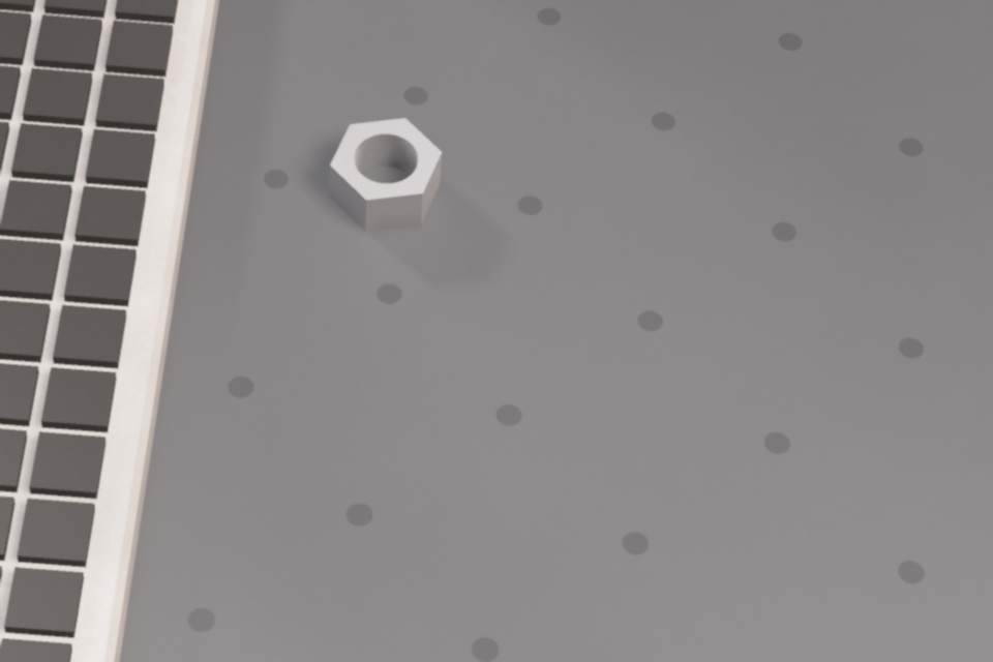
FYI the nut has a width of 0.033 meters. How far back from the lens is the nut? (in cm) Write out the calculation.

Physical span ≈ 3.3 cm (given)
Edges: (330, 181), (439, 168)
Span in the image = √((439 - 330)² + (181 - 168)²) = 110 px
Focal length ≈ 2840 px
Distance = focal length × physical span / span in the image = 2840 × 3.3 / 110 = 85.2 cm
